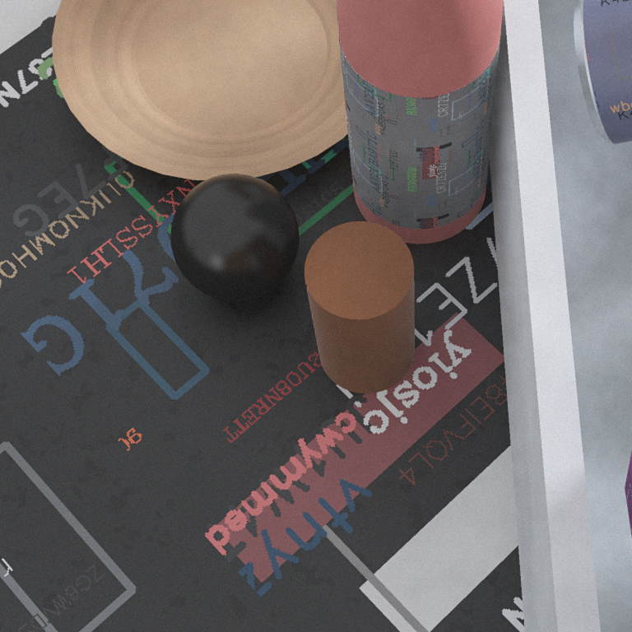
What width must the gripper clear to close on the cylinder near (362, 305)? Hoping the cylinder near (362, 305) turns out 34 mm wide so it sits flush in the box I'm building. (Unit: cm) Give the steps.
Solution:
Depth ~ 51.7 cm
Edges: (310, 308), (414, 306)
Apparent span = sqrt((414 - 310)**2 + (308 - 306)**2) = 104 px
Focal length ~ 1290 px
Physical span = depth * apparent span / focal length = 51.7 * 104 / 1290 = 4.2 cm
